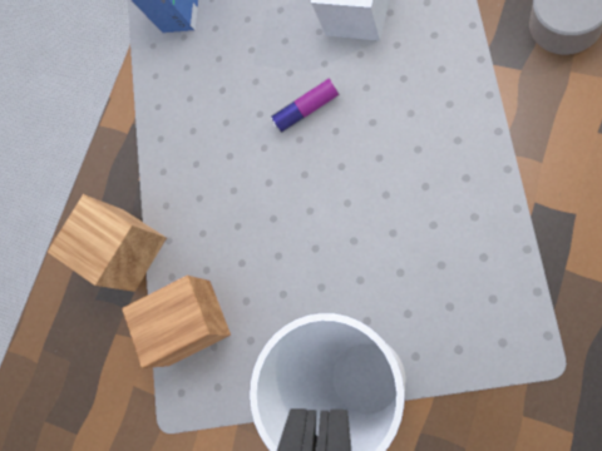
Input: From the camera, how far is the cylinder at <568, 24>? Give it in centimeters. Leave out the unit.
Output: 33.3
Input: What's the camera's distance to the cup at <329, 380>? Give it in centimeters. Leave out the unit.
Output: 34.3
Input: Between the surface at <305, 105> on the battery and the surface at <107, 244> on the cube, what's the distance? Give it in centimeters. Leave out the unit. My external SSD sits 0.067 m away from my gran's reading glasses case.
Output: 16.3
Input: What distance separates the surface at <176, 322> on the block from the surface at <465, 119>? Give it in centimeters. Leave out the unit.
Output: 23.3
